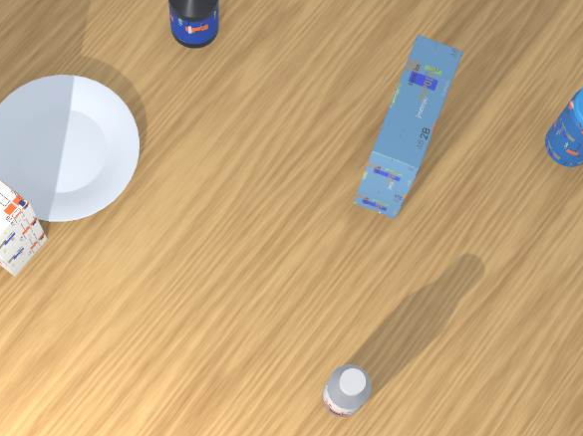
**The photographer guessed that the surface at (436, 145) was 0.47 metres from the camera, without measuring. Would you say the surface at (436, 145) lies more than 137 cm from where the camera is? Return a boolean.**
True

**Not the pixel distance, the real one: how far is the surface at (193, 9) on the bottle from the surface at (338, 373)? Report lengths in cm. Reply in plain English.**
About 50 cm.

